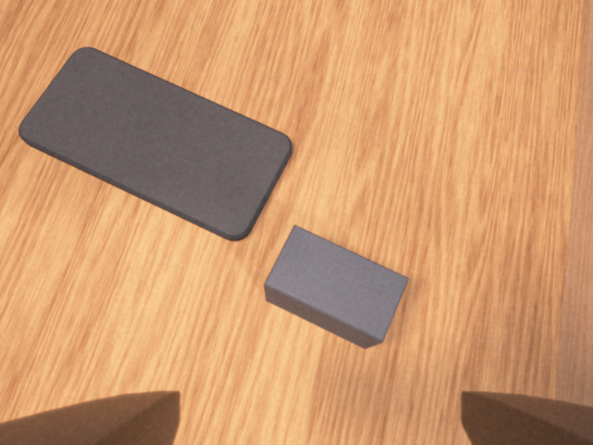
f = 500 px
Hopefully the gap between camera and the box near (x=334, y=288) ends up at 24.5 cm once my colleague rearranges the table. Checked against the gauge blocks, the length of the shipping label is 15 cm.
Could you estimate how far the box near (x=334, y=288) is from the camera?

23.6 cm.

